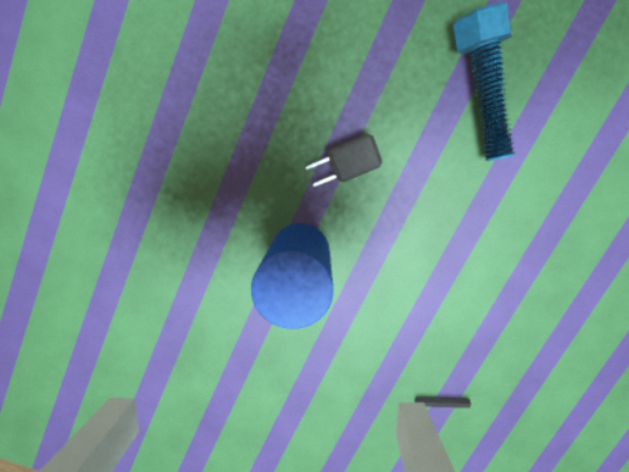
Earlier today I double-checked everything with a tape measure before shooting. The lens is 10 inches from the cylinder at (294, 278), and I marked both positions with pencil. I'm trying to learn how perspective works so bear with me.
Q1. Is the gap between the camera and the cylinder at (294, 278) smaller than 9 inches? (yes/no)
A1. no

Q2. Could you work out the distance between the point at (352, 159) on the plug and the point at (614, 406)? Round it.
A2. 16 inches

